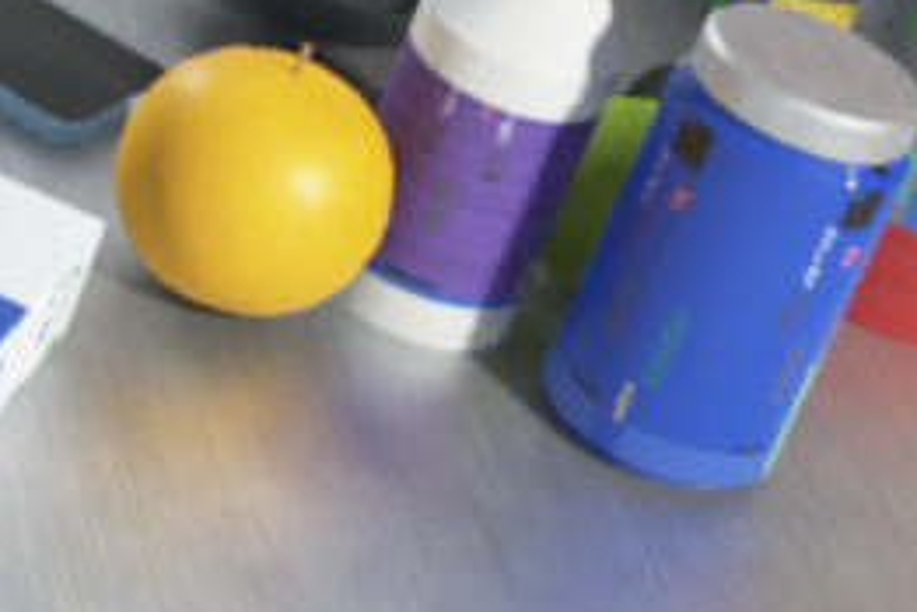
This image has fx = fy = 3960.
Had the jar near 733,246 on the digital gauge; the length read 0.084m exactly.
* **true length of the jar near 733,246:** 0.084m
